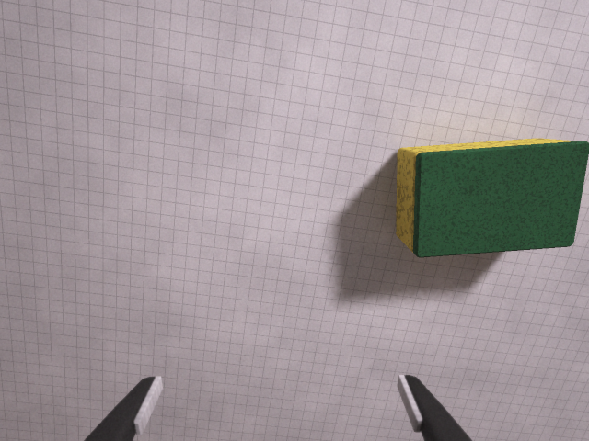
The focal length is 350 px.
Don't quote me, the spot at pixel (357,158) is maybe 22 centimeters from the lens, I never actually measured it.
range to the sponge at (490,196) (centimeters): 18.6
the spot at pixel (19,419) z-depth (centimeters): 26.4
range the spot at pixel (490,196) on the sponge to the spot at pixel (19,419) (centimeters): 36.2
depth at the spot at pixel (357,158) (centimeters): 21.7
